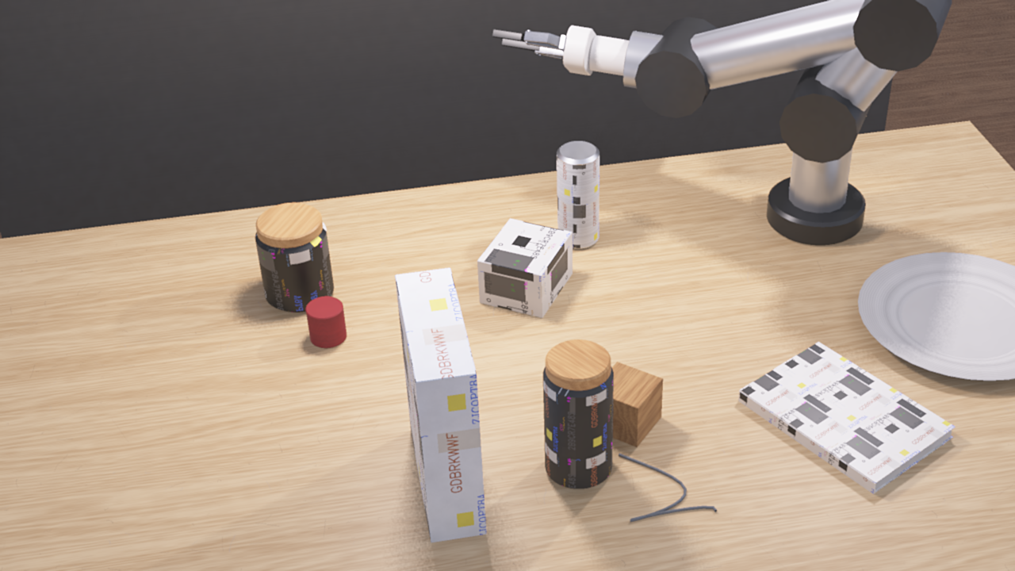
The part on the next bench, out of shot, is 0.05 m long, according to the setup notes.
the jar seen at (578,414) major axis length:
0.16 m
